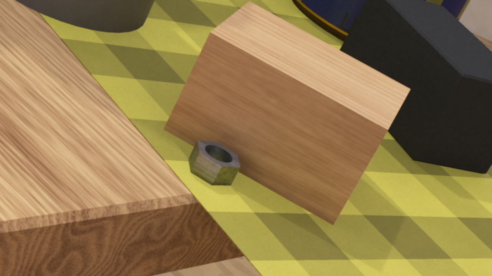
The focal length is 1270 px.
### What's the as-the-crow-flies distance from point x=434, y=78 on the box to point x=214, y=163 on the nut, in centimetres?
11.6 cm

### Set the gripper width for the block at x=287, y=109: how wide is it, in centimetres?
5.8 cm

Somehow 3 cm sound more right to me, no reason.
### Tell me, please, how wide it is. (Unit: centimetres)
5.8 cm

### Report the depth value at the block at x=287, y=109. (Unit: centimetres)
36.5 cm

